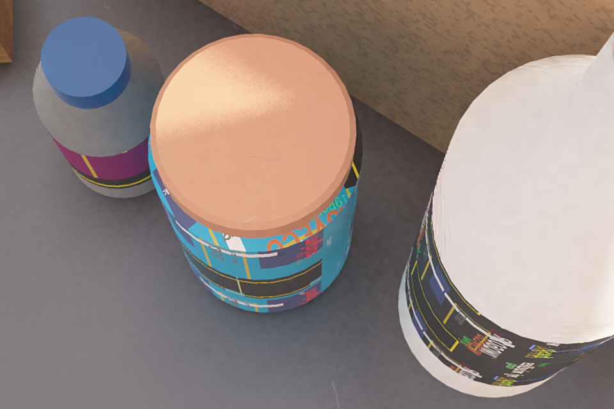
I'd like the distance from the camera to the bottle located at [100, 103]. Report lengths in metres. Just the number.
0.449

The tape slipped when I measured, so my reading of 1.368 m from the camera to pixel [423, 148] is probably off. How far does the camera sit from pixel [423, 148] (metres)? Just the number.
0.541

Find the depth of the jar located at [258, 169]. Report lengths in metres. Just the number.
0.393

